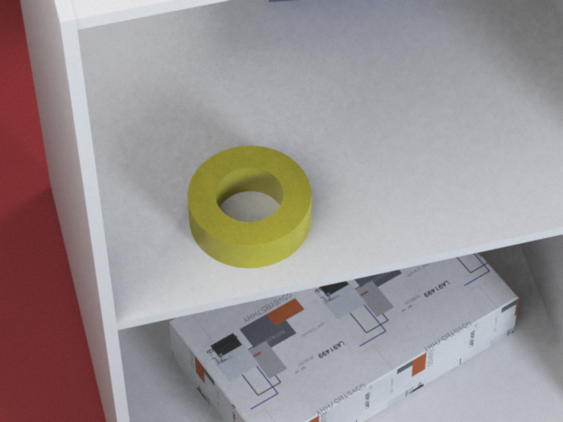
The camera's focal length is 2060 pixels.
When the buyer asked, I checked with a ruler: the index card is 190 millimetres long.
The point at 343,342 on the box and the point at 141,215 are 204 millimetres apart.
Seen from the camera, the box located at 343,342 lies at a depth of 1152 millimetres.
